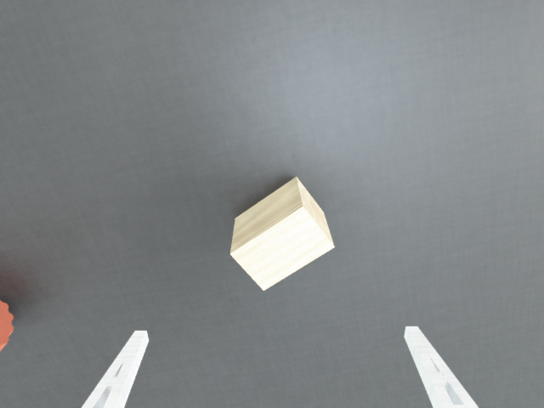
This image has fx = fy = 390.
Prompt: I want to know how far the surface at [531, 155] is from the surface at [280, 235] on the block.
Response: Just about 0.136 m.

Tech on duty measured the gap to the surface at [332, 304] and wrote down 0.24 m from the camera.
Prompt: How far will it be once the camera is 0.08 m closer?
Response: That would be 0.16 m.

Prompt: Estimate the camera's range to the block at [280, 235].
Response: That's 0.177 m.

